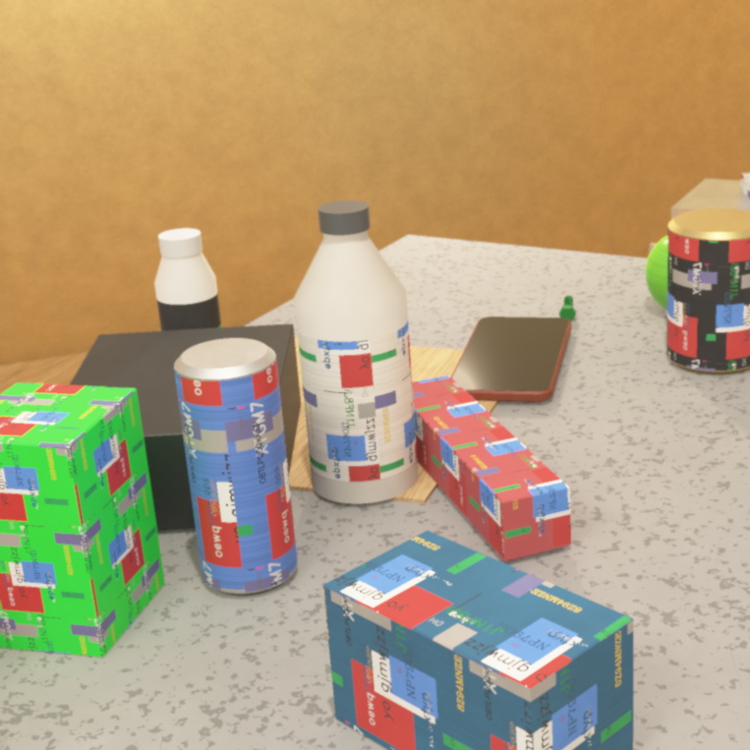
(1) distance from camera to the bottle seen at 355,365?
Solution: 0.808 m
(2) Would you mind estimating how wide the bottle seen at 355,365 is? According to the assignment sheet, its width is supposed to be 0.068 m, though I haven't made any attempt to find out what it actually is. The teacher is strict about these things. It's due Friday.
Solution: 0.065 m
